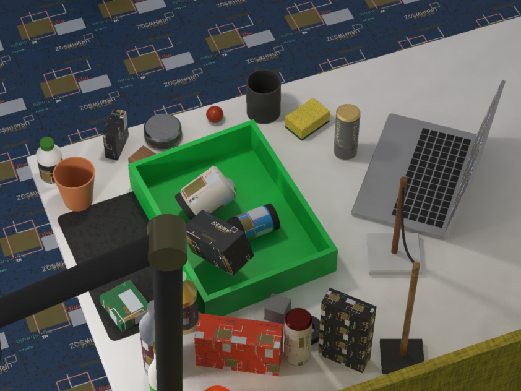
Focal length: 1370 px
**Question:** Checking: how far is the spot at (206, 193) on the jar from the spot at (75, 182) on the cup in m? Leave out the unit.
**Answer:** 0.31

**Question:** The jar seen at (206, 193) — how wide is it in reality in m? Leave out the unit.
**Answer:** 0.11

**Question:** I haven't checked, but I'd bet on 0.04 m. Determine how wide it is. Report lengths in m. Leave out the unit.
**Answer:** 0.11

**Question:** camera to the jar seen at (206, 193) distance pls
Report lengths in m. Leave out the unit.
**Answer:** 2.88

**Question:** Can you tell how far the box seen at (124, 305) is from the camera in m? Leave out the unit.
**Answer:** 2.78

